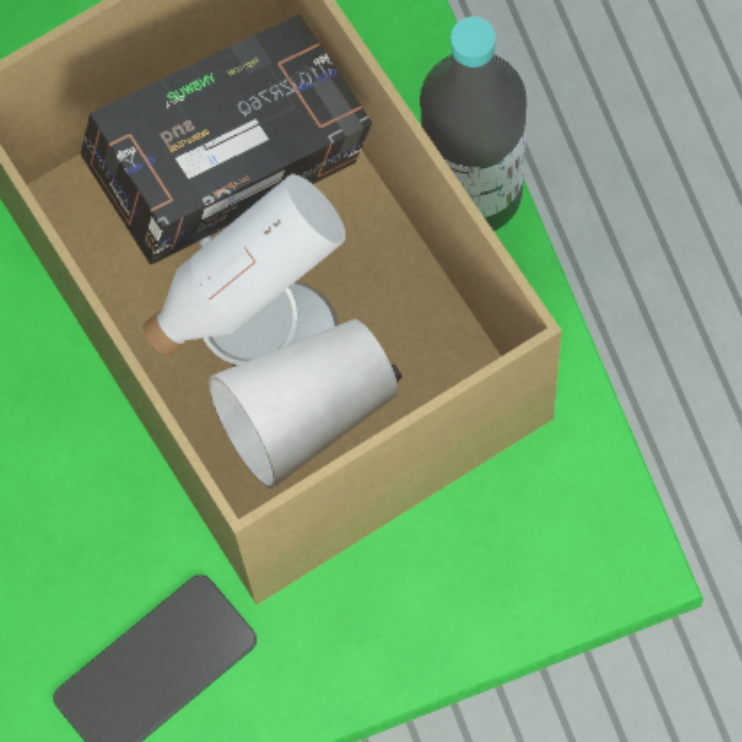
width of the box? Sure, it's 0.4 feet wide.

0.4 feet.

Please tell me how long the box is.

Around 0.7 feet.

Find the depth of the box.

Around 8.3 feet.

